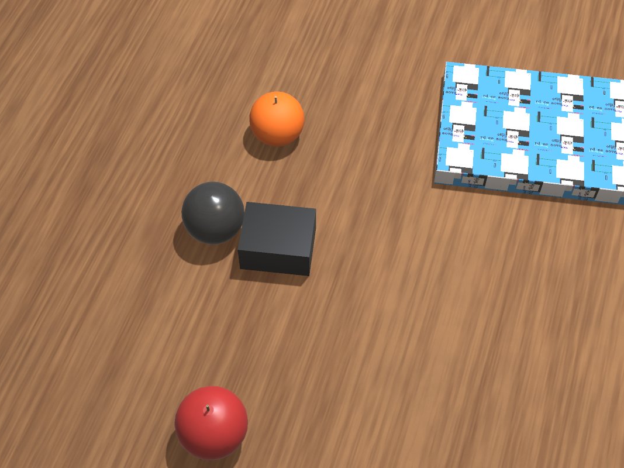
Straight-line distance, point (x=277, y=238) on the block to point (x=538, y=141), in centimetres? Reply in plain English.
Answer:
Around 32.1 cm.
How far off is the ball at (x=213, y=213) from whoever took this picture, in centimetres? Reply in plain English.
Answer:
101.5 cm or so.
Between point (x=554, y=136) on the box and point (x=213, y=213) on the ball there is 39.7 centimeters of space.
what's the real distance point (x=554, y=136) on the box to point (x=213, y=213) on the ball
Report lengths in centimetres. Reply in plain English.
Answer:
The answer is 39.7 cm.
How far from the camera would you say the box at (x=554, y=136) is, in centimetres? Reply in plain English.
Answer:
That's 111 cm.
